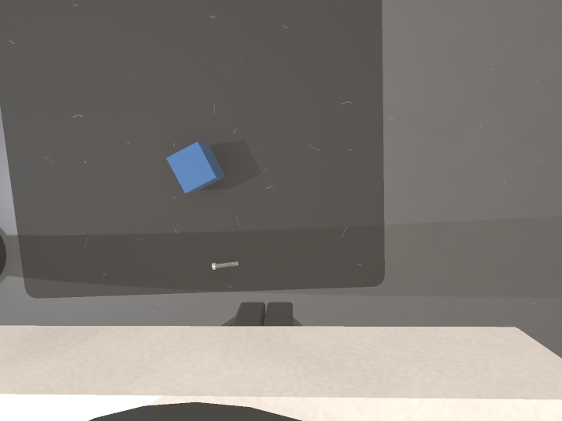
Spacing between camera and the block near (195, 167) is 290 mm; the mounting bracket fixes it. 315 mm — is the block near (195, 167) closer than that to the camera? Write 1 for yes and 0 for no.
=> 1
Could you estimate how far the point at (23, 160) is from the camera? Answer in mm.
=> That's 336 mm.
